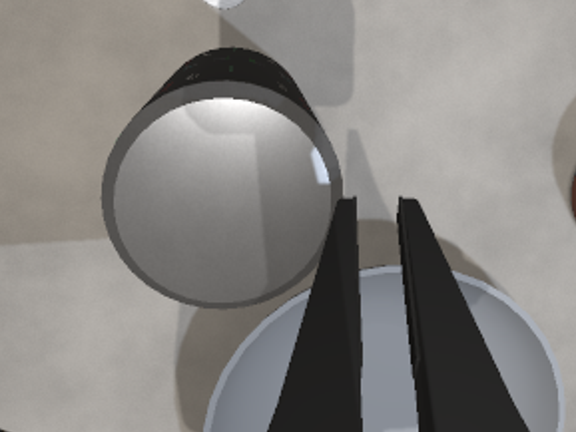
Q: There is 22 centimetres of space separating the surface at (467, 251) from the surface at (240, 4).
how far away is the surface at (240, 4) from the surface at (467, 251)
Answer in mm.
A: 220 mm
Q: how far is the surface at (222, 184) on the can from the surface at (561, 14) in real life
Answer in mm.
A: 270 mm
